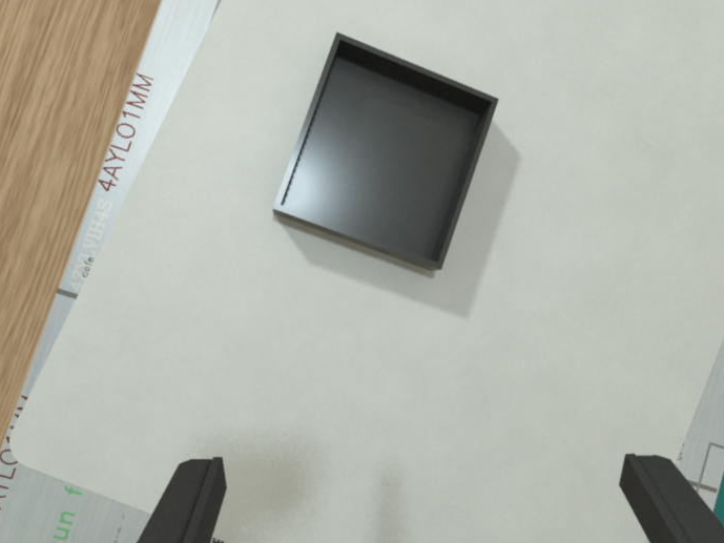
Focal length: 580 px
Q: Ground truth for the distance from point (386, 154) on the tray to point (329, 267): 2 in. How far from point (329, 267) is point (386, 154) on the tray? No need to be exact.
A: 2 in
